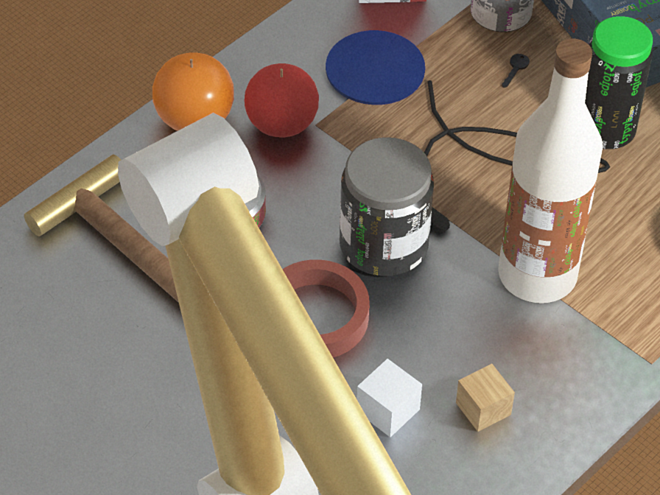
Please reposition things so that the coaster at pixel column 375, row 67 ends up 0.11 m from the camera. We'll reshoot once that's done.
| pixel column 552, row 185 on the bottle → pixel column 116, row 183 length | 0.46 m. |
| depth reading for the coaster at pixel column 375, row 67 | 1.98 m. |
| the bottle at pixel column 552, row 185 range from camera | 1.66 m. |
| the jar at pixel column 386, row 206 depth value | 1.73 m. |
